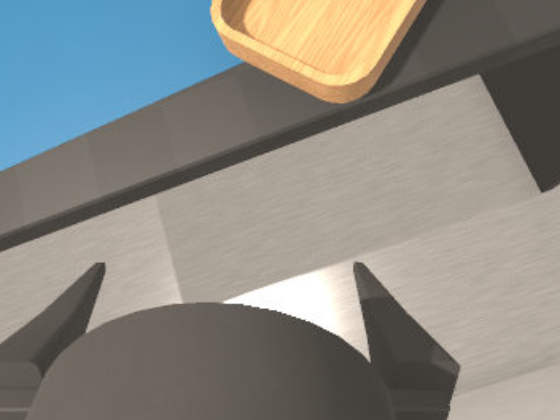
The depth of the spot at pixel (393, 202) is 112.3 cm.
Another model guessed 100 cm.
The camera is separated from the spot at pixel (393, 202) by 112.3 cm.
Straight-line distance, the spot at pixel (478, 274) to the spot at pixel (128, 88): 91.3 cm.
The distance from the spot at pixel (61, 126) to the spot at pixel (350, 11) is 22.1 cm.
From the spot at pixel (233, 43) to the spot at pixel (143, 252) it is 94.4 cm.
